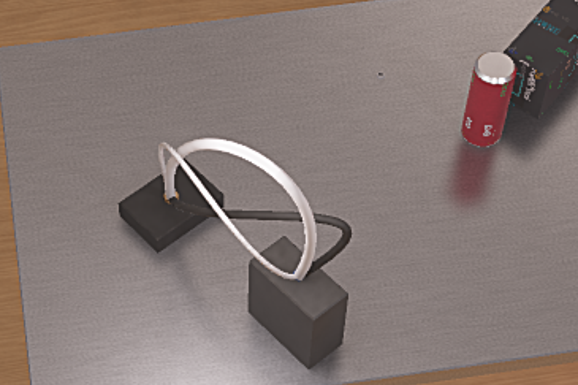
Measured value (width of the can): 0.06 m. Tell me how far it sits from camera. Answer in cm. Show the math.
Real size ≈ 6.0 cm (your figure)
Edge pixels: (468, 95), (506, 103)
Size in pixels = √((506 - 468)² + (103 - 95)²) = 39 px
Focal length ≈ 1510 px
Depth = focal length · real size / size in pixels = 1510 · 6.0 / 39 = 232.3 cm
